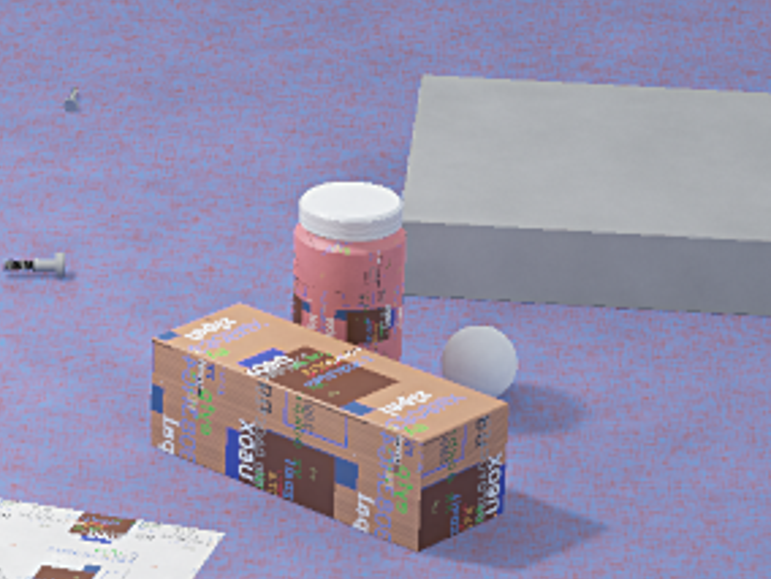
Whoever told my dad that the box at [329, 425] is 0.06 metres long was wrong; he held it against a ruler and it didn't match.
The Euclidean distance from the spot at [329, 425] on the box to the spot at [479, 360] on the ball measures 0.17 metres.
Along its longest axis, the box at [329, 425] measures 0.21 metres.
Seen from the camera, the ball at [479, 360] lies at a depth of 2.93 metres.
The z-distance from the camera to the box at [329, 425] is 2.8 metres.
